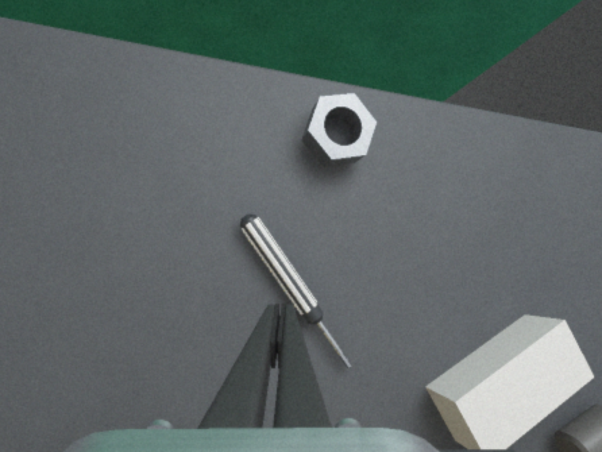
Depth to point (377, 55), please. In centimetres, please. ~63.3 centimeters
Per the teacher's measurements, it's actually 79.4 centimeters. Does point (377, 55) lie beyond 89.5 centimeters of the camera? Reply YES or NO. NO
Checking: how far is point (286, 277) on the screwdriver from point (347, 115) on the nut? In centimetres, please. ~13.8 centimeters
